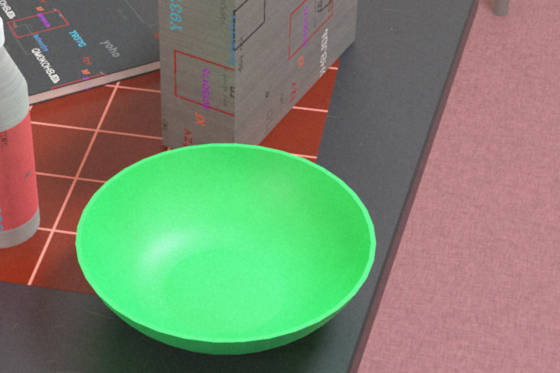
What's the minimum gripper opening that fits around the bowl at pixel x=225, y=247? Around 18.4 cm
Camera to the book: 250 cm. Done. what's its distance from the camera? 250 cm
